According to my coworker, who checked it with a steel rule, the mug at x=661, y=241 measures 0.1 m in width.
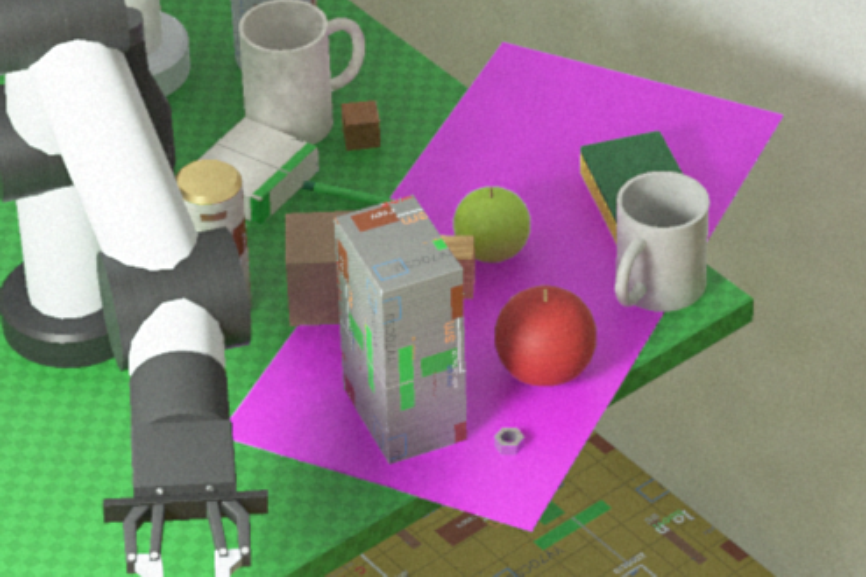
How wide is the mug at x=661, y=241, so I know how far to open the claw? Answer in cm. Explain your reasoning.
Physical size = 10.0 cm (from the question)
So the width is 10.0 cm.
